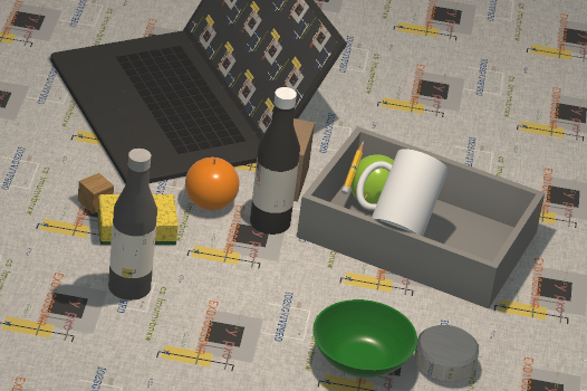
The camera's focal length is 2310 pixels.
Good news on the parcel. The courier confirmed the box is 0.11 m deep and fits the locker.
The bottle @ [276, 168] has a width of 0.06 m.
